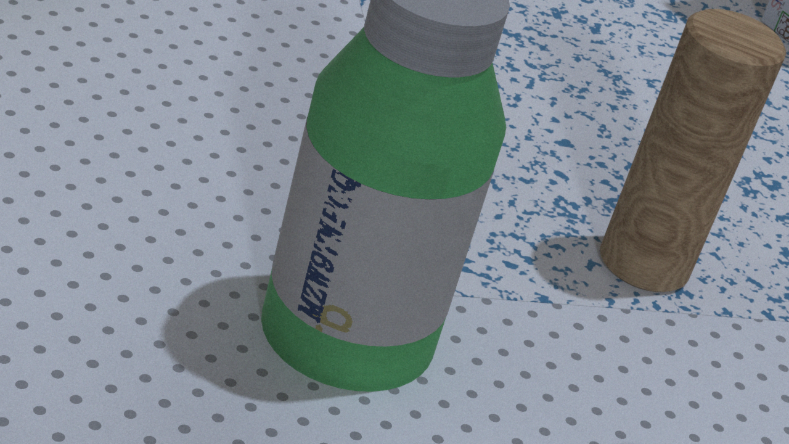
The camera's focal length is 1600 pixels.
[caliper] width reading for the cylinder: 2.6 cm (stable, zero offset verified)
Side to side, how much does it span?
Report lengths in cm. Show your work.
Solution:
Actual span ≈ 2.6 cm (your figure)
So the width is 2.6 cm.
